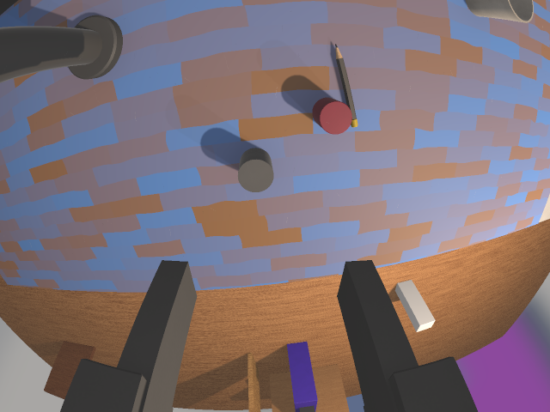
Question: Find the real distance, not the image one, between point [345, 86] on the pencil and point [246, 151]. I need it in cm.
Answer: 15.8 cm.

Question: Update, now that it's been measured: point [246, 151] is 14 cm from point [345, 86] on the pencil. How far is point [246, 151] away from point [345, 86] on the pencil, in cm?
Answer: 14 cm.

